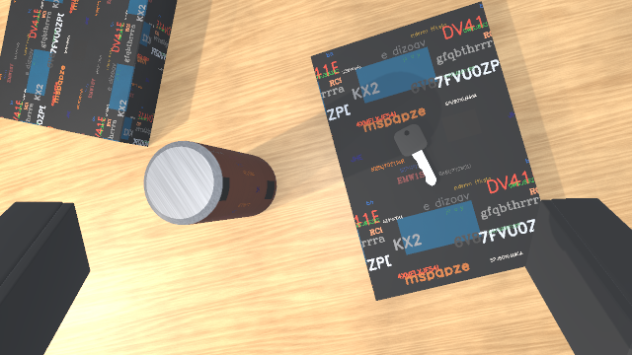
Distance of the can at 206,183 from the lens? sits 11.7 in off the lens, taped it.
11.7 in, going by the figure you gave.
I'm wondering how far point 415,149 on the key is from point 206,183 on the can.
Straight line: 6 in.
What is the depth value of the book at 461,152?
14.7 in from the camera.
